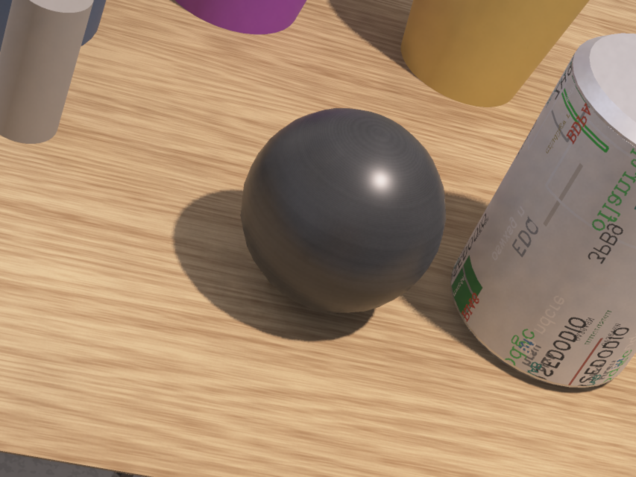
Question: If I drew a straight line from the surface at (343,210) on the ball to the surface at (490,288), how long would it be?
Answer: Approximately 7.7 centimeters.

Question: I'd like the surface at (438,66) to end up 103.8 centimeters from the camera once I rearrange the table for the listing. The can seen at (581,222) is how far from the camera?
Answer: Maybe 44.5 centimeters.

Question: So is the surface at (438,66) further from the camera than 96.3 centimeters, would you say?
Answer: No

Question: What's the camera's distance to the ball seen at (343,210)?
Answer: Its depth is about 43.1 centimeters.

